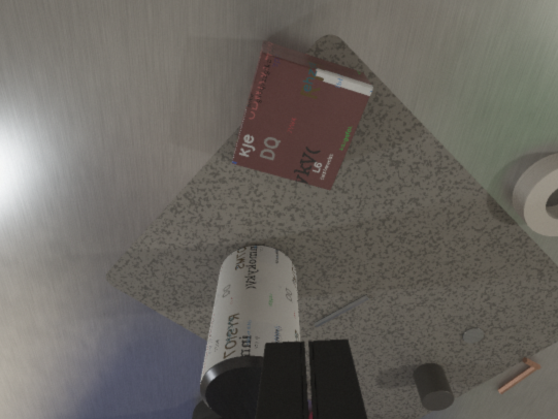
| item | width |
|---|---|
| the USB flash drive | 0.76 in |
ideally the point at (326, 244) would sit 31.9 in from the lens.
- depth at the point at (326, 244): 14.2 in
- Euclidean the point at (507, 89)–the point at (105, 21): 10.5 in
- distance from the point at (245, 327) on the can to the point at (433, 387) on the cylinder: 9.4 in
